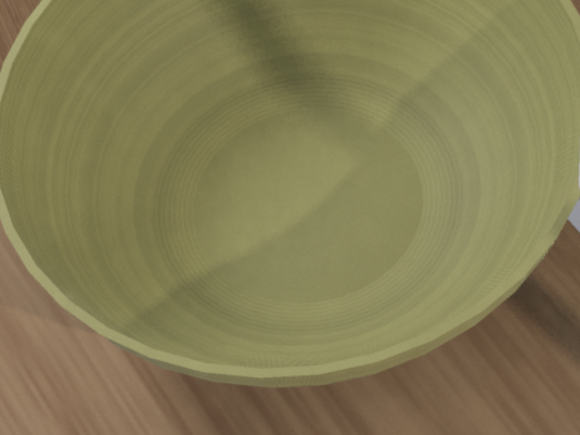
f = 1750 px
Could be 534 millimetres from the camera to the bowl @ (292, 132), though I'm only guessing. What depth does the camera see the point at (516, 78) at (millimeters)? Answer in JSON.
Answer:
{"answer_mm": 594}
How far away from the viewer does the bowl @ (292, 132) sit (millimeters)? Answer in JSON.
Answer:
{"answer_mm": 623}
